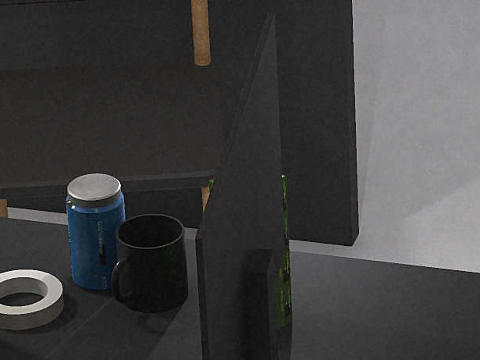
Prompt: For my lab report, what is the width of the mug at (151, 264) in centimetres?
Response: Something like 10 centimetres.

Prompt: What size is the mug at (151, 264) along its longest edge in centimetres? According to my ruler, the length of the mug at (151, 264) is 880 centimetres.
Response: 880 centimetres can't be right. It looks like about 14 centimetres.

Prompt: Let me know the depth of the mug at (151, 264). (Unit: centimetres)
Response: Roughly 411 centimetres from the viewpoint.

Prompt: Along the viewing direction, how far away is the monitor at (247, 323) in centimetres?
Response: About 373 centimetres.

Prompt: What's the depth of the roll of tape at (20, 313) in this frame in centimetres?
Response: Approximately 413 centimetres.

